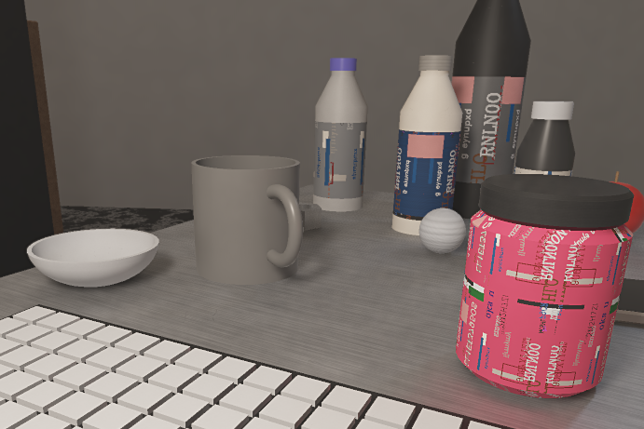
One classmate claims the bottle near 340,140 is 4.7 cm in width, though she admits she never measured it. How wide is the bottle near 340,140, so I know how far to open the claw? 5.7 cm
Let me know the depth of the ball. 47.4 cm
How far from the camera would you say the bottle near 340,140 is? 62.9 cm
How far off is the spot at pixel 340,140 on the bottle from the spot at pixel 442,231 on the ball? 20.4 cm
